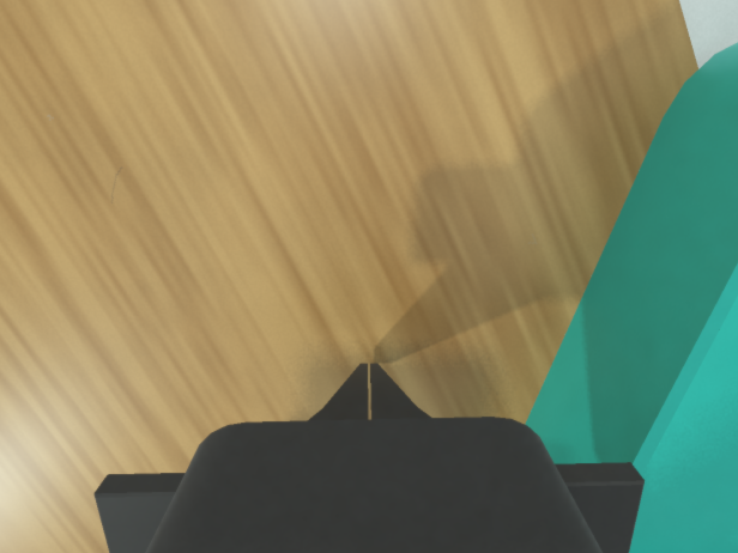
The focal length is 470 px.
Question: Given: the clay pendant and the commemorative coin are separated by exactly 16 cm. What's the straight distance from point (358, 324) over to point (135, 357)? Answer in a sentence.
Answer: It comes to 7.4 cm.

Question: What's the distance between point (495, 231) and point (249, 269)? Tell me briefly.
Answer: Around 7.7 cm.

